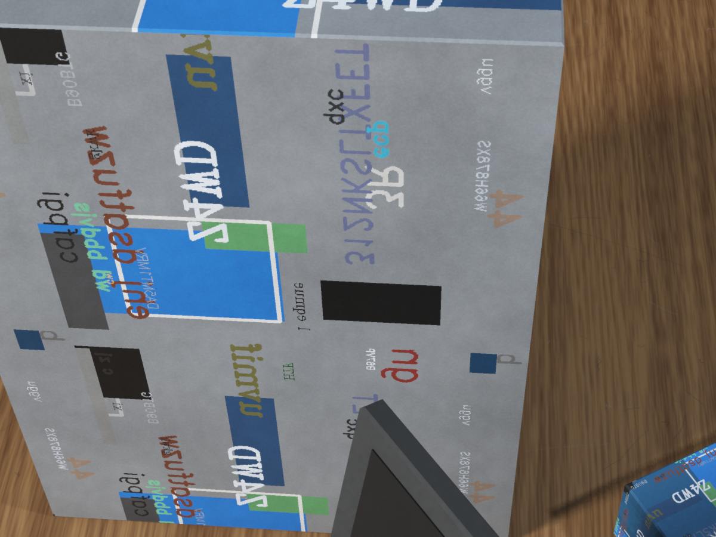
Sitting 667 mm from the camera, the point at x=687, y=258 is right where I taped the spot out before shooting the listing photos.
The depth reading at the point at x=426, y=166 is 400 mm.
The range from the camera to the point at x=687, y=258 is 667 mm.
